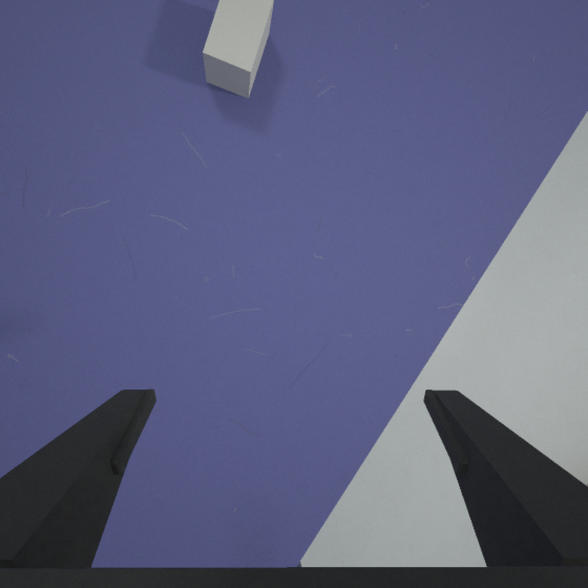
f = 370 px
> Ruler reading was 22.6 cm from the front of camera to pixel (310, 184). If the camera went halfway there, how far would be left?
11.3 cm
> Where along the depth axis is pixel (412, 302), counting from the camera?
23.9 cm
